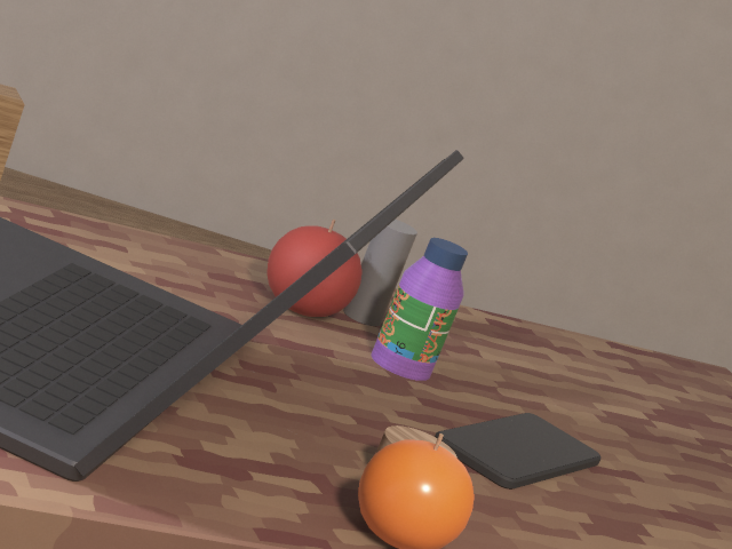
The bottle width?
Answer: approx. 4.7 cm
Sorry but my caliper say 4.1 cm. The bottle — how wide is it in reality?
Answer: 4.1 cm
